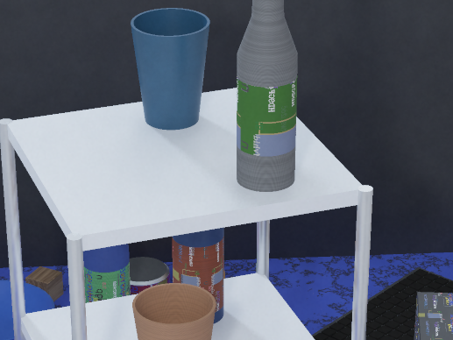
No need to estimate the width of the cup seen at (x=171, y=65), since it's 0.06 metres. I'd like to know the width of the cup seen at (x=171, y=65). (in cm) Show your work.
Actual size ≈ 6.0 cm (from the question)
No estimate is needed, so the answer is 6.0 cm.
